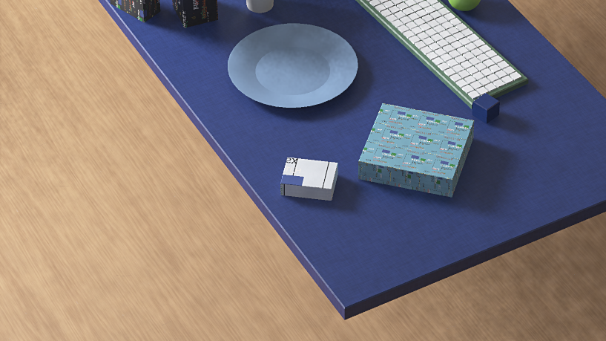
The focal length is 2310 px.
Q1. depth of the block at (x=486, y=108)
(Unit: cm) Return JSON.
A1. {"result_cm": 418}

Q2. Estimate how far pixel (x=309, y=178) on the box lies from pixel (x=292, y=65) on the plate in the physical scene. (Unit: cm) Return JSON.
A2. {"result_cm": 34}

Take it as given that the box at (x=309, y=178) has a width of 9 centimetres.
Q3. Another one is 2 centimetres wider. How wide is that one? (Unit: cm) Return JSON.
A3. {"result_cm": 11}

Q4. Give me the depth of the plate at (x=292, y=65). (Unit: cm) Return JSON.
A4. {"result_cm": 419}

